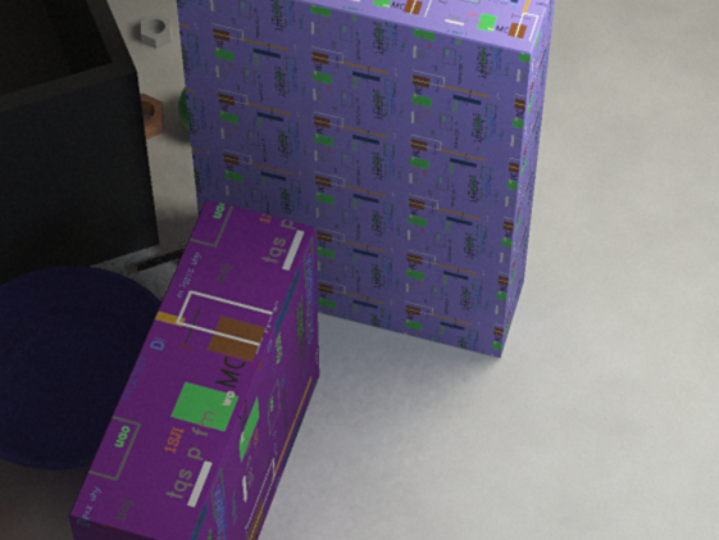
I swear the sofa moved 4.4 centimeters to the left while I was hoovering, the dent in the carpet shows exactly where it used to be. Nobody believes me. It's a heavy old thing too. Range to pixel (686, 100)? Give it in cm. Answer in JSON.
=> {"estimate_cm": 144.3}
